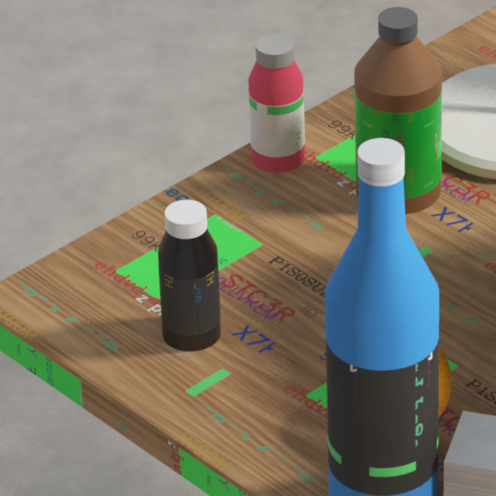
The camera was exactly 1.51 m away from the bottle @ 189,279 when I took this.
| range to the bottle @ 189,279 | 1.51 m |
